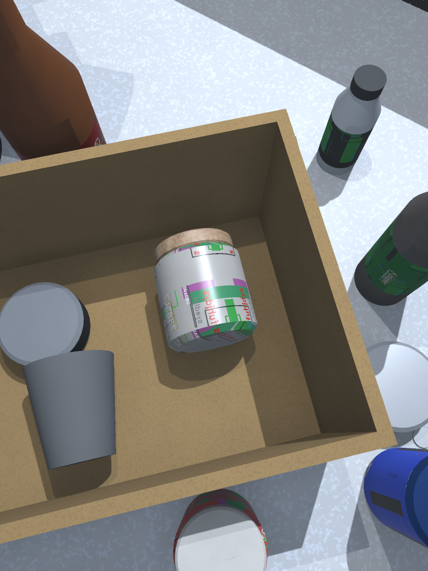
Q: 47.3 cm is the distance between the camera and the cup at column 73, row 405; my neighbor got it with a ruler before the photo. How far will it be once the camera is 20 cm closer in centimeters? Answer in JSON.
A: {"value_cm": 27.3}
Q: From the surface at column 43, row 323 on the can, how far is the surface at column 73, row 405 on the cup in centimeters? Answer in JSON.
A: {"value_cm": 12.3}
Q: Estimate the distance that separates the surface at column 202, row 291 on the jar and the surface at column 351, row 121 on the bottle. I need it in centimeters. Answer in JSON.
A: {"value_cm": 27.3}
